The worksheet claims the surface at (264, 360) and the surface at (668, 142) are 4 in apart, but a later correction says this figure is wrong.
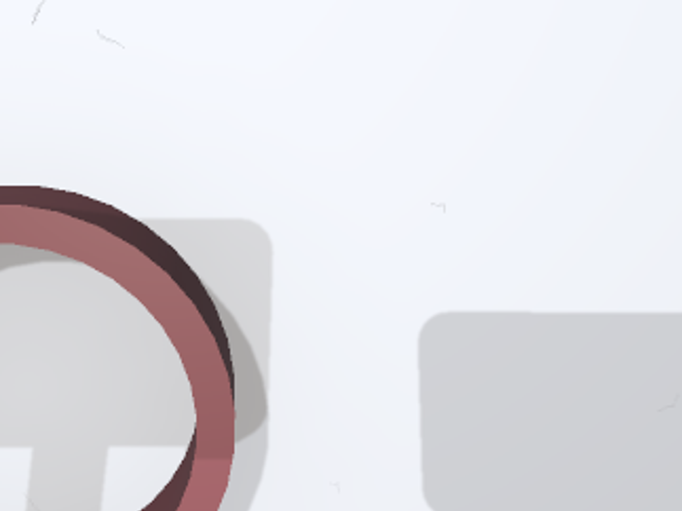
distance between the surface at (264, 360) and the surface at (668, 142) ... 3.9 in
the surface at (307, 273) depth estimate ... 8.7 in
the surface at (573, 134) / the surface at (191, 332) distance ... 3.6 in
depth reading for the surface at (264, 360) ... 8.9 in
